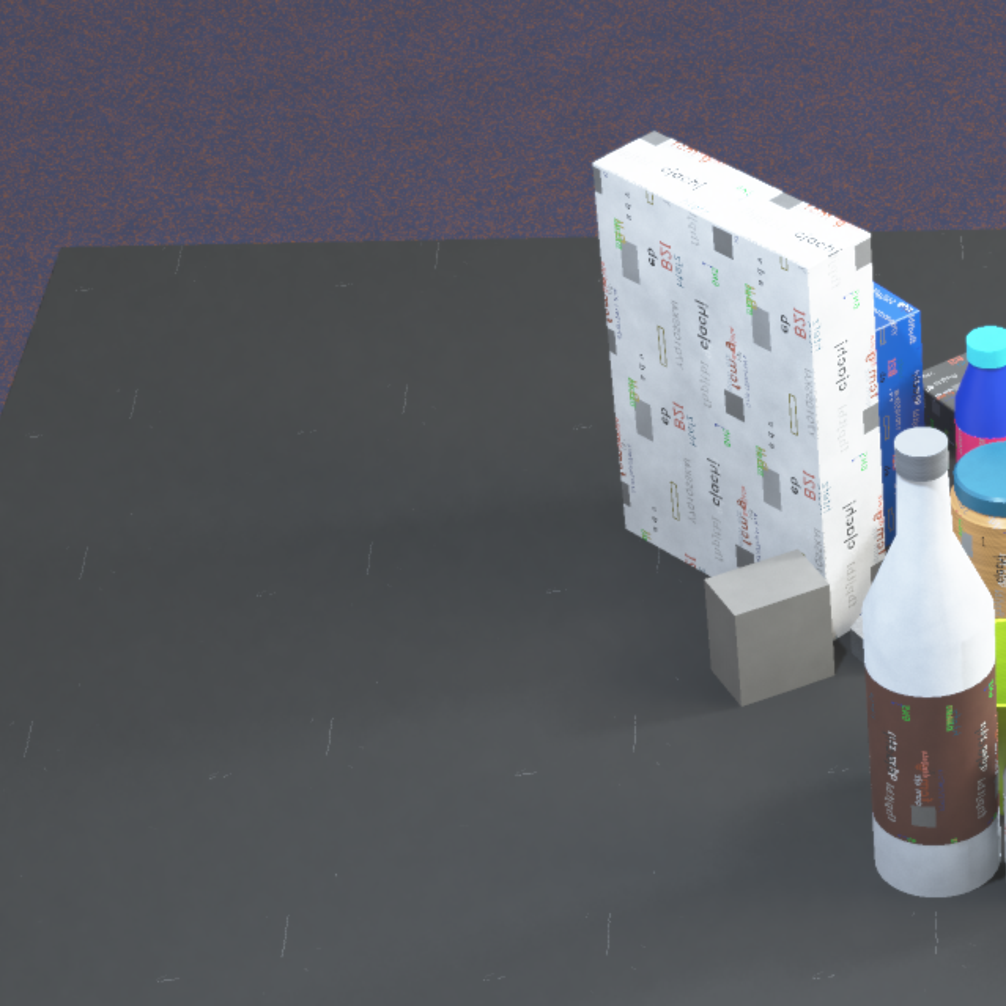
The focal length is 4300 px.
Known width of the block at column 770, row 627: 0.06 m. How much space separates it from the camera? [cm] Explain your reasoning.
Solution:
True size ≈ 6.0 cm (given)
Edge pixels: (711, 646), (829, 608)
Apparent size = √((829 - 711)² + (646 - 608)²) = 124 px
Distance from the camera = focal length × true size / apparent size = 4300 × 6.0 / 124 = 208.1 cm
